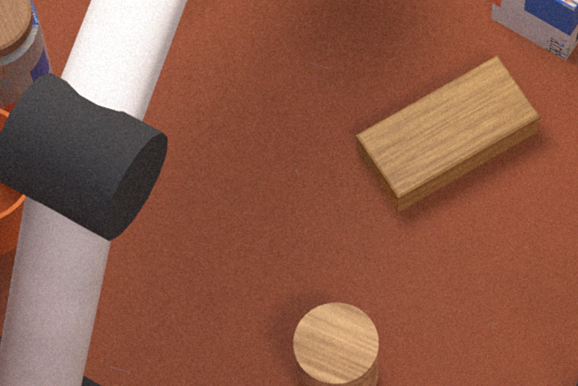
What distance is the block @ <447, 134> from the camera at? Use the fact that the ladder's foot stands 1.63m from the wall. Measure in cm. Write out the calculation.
Real size ≈ 12.4 cm
Edge pixels: (373, 176), (521, 90)
Size in pixels = sqrt((521 - 373)^2 + (176 - 90)^2) = 171 px
Focal length ≈ 2530 px
Depth = focal length * real size / size in pixels = 2530 * 12.4 / 171 = 183.5 cm
